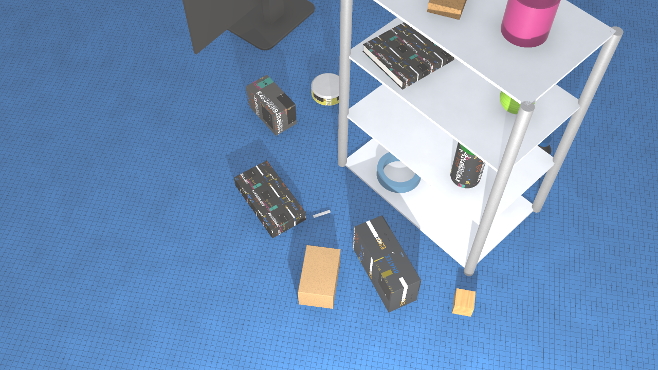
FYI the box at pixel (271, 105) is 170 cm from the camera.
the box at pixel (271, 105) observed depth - 170 cm
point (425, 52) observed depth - 137 cm
